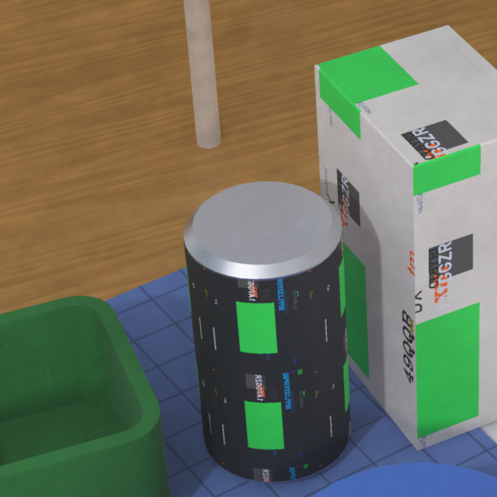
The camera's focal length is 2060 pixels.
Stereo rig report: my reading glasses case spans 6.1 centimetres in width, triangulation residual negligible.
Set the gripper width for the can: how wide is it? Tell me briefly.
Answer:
Something like 6.5 centimetres.
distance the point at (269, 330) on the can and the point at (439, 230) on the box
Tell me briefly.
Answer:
About 8.1 centimetres.
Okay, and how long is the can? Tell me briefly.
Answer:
Roughly 13.3 centimetres at its longest.
